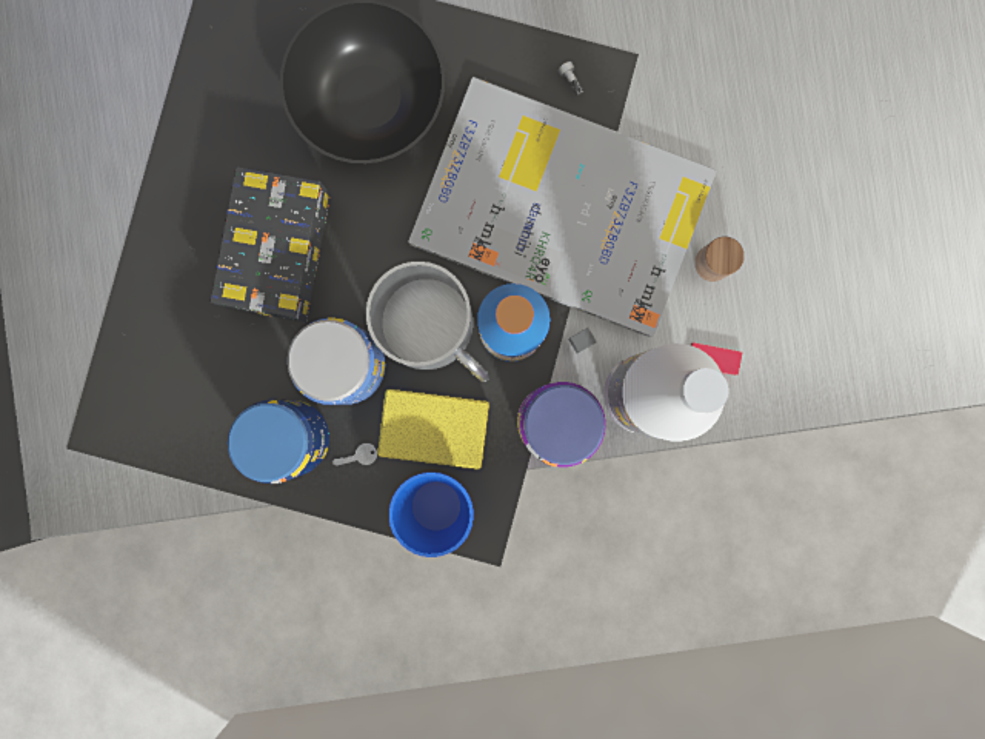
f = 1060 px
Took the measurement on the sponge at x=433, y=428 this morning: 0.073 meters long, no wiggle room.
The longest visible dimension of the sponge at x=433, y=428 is 0.073 meters.
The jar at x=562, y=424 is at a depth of 0.669 meters.
